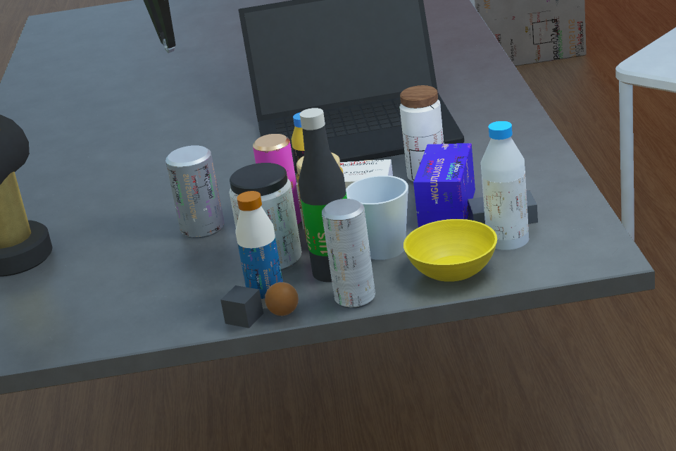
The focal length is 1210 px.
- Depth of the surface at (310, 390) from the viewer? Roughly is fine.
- 8 ft.
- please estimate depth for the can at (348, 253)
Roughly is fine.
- 5 ft.
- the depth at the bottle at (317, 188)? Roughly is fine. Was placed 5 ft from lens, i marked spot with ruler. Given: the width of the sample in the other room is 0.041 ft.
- 5 ft.
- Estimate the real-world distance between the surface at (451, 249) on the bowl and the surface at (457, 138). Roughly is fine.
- 1 ft.
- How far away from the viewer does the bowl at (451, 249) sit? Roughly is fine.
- 5 ft.
